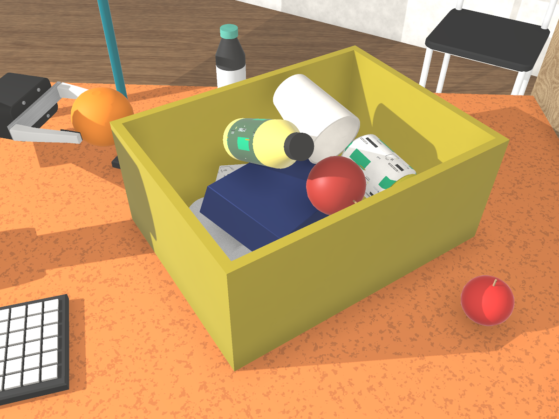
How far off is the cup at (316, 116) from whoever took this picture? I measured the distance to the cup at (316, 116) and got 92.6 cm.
92.6 cm.
